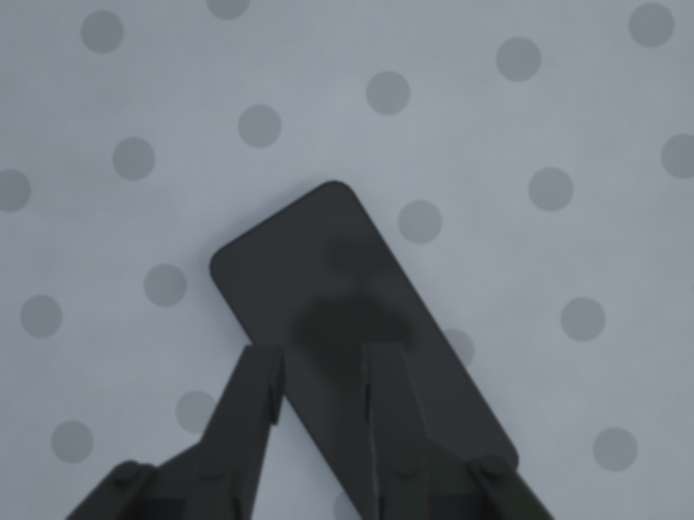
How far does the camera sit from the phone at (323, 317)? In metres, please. 0.21 metres.
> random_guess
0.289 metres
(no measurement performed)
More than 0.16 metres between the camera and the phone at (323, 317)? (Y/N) Y.
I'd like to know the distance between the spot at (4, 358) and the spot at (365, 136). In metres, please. 0.192 metres.
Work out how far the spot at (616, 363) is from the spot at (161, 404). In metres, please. 0.203 metres.
